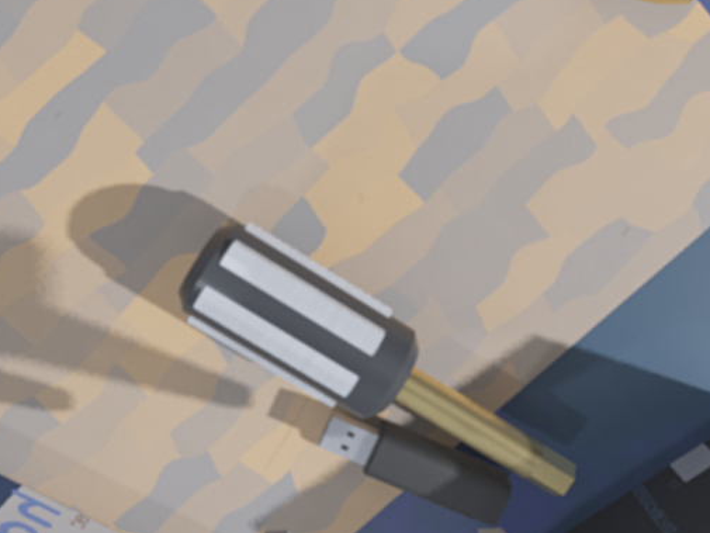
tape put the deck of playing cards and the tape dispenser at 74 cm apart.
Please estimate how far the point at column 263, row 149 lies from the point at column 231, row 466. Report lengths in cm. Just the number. 7.8
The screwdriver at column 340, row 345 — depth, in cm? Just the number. 17.3
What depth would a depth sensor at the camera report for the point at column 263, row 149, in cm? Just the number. 19
